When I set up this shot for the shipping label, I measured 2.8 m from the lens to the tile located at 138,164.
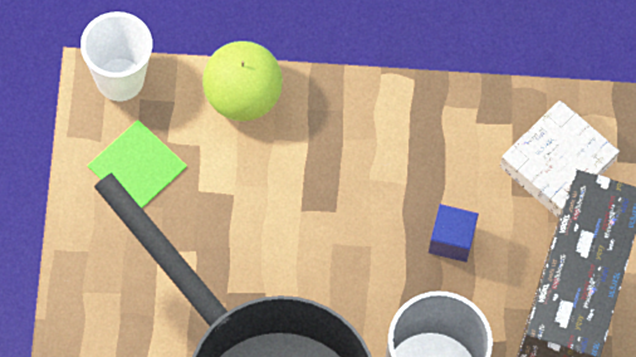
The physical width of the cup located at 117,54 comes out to 0.08 m.
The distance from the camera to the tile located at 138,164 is 2.8 m.
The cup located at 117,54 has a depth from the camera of 2.84 m.
